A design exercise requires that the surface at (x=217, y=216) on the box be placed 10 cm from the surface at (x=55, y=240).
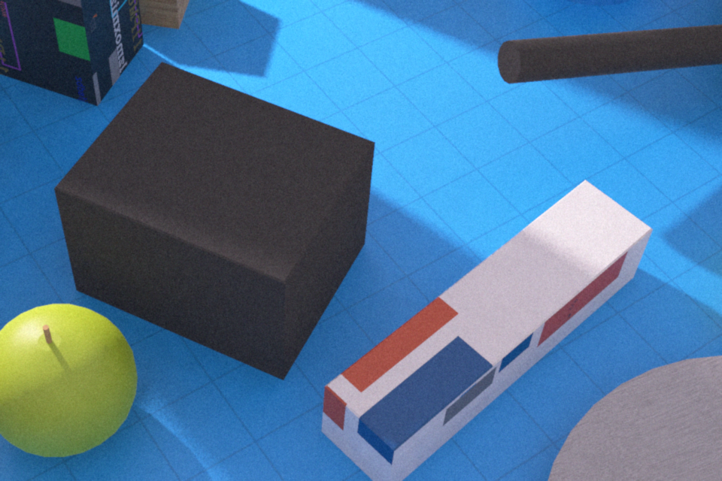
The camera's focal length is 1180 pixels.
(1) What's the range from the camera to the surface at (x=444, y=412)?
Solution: 50.4 cm
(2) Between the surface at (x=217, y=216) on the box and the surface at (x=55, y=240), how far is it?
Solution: 12.4 cm
